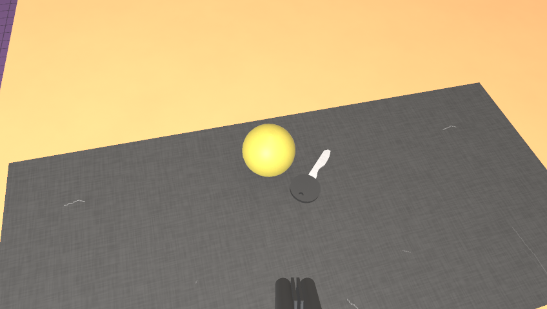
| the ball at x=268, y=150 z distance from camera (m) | 0.27 |
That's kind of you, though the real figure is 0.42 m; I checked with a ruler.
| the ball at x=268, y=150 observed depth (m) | 0.42 |
